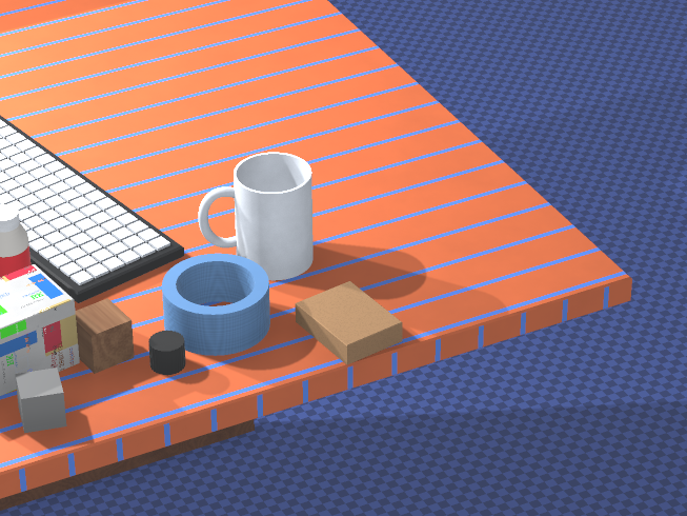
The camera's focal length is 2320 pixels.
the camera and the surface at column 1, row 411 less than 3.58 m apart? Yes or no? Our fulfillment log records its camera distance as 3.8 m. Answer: No
